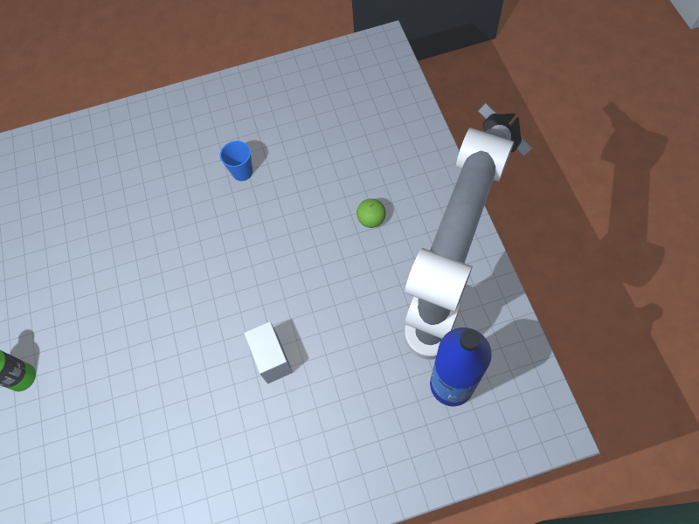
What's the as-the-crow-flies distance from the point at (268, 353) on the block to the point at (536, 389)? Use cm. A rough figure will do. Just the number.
53
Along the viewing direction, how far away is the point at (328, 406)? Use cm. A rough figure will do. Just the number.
124
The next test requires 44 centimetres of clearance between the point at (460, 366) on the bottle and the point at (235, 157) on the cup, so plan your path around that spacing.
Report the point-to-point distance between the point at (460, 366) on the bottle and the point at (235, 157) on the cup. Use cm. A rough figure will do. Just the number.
76
